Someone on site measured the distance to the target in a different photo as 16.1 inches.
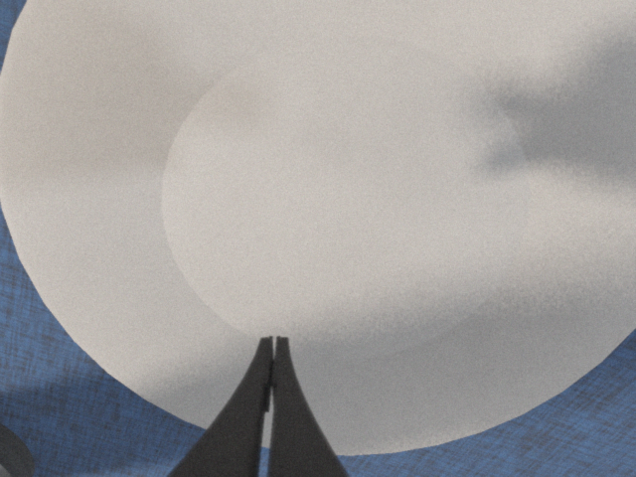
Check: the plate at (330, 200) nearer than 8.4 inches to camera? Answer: yes
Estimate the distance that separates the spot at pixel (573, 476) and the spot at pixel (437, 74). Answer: approx. 9.8 inches
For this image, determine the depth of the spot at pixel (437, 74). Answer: approx. 6.2 inches
